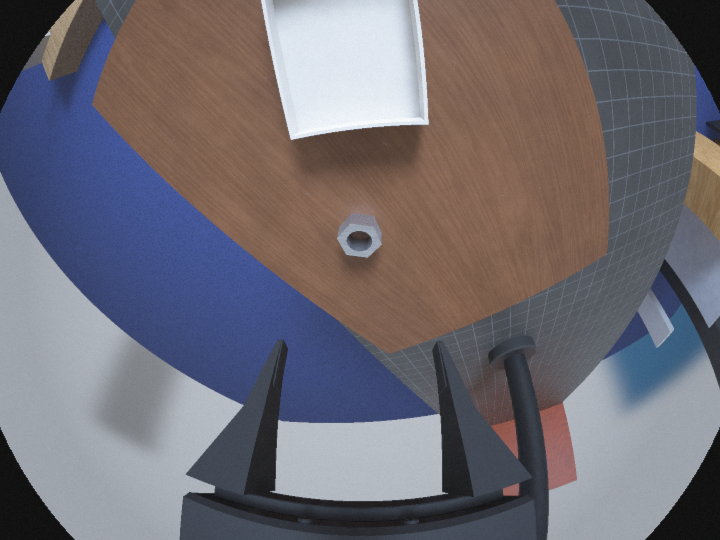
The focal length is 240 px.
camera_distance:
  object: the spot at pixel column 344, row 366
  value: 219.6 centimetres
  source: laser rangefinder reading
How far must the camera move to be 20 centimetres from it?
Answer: 199.6 centimetres
